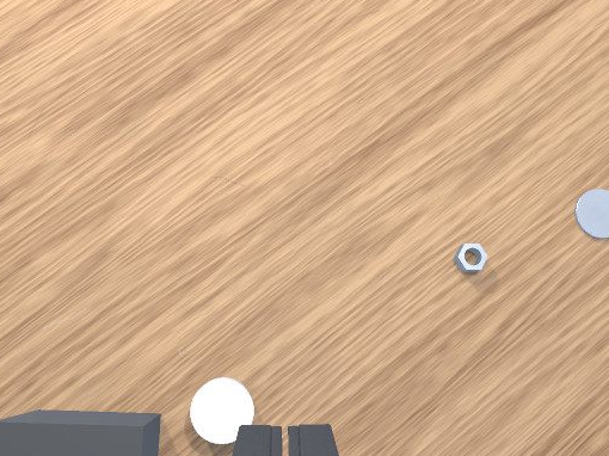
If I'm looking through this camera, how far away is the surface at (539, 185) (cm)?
roughly 32.2cm
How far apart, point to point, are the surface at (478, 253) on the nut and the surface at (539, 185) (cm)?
roughly 5cm
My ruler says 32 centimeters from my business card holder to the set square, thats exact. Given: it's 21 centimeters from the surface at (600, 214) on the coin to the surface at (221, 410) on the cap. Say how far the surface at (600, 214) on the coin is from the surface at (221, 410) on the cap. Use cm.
21cm
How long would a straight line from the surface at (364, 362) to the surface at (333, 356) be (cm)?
roughly 1.5cm
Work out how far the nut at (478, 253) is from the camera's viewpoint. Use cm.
roughly 30.6cm
